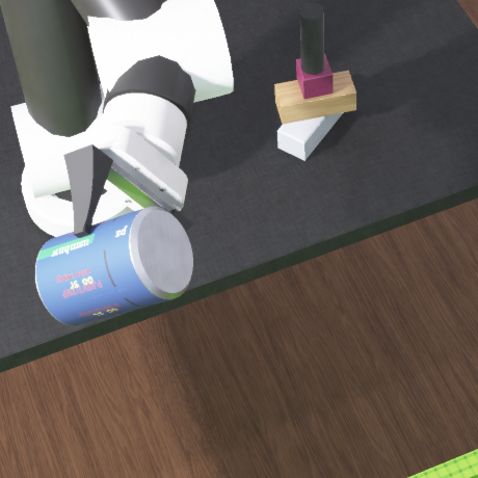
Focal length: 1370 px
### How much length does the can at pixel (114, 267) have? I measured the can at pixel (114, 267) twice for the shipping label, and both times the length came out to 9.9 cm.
9.9 cm

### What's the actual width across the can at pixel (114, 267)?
about 5.7 cm

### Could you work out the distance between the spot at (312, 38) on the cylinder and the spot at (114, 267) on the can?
about 36.4 cm

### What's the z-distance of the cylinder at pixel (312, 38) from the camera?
about 112.9 cm

